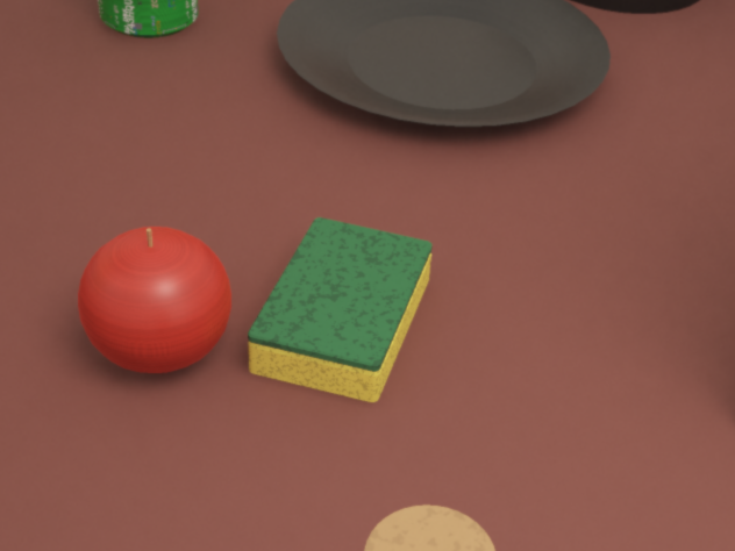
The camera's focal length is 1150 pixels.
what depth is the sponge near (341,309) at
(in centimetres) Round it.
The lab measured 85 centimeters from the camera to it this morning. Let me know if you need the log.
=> 85 centimeters
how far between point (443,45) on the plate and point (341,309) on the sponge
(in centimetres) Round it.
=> 49 centimeters
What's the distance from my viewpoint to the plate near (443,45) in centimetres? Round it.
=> 124 centimeters
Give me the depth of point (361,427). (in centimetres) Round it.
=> 81 centimeters
